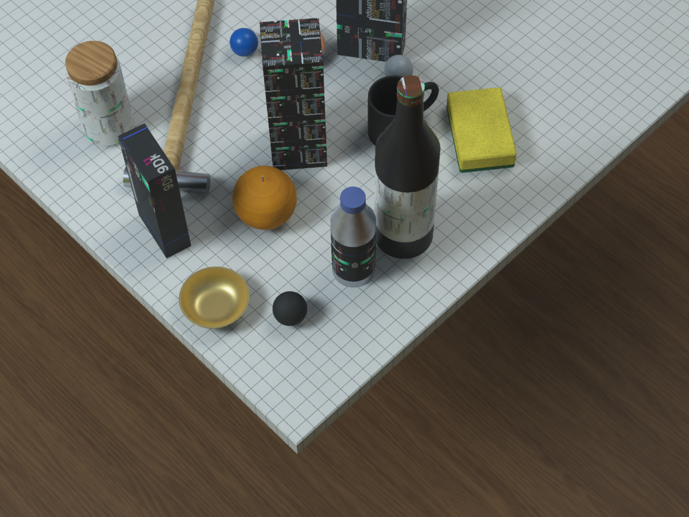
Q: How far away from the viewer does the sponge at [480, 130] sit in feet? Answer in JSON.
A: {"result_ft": 5.7}
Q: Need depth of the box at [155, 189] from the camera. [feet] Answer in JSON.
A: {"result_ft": 5.1}
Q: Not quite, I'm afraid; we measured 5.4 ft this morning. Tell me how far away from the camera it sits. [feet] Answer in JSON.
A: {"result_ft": 5.4}
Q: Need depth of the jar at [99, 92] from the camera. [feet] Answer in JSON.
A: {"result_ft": 5.8}
